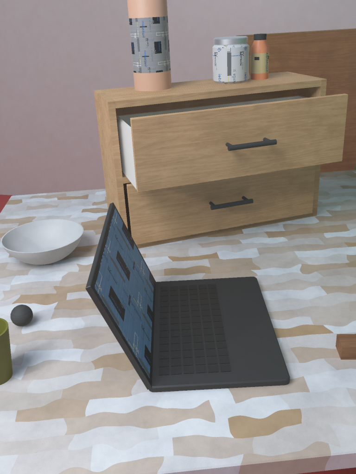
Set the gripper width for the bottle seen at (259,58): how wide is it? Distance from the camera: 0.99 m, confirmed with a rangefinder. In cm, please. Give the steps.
Distance ~ 99.0 cm (as stated)
Edges: (251, 56), (268, 57)
Size in pixels = sqrt((268 - 251)**2 + (57 - 56)**2) = 17 px
Focal length ~ 490 px
Real size = distance * size in pixels / focal length = 99.0 * 17 / 490 = 3.4 cm
